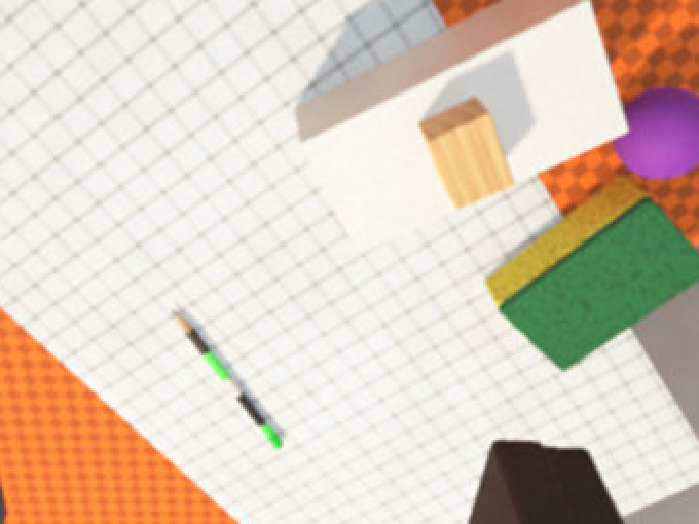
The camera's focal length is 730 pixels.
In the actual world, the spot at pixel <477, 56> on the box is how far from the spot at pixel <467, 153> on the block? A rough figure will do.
4cm.
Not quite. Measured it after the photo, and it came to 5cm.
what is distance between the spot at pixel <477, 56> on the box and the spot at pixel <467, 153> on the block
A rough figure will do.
5cm.
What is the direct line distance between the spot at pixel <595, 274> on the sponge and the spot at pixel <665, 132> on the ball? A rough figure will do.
10cm.
